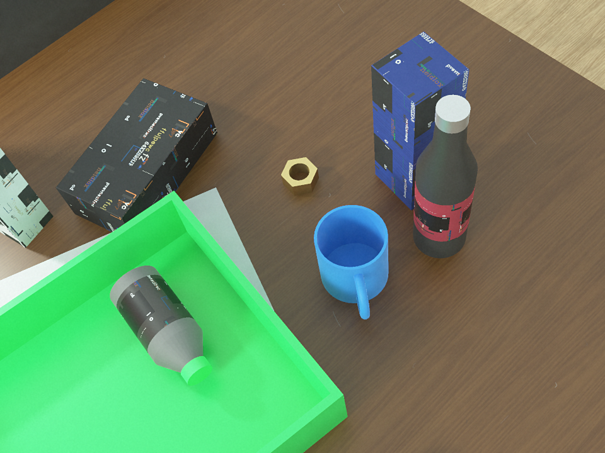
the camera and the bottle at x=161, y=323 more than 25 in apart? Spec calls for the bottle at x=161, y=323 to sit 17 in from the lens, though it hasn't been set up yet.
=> yes
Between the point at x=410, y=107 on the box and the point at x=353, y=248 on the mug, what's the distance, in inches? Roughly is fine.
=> 8 in
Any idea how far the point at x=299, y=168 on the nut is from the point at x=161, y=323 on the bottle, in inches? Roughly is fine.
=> 10 in
